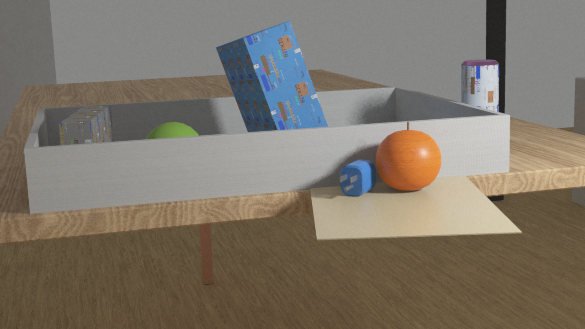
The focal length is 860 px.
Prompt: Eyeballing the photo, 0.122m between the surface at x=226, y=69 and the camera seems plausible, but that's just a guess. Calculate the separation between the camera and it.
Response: 1.262m.

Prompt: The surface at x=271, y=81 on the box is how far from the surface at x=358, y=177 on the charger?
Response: 0.179m.

